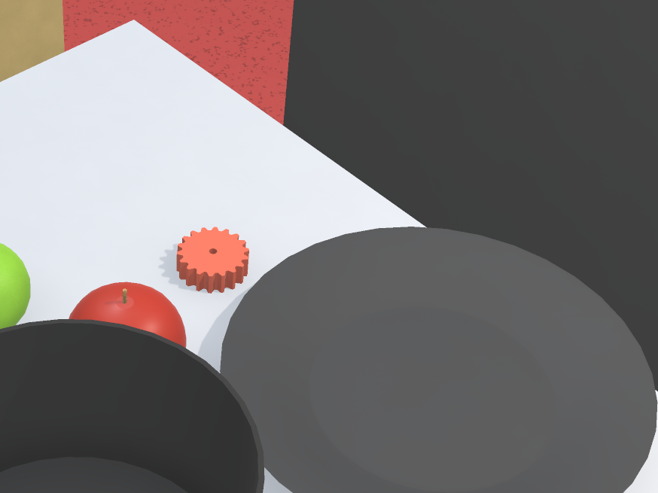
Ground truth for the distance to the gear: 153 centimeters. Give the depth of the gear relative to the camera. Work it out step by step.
Distance from the camera ≈ 153.0 cm (as stated)
So the depth is 153.0 cm.
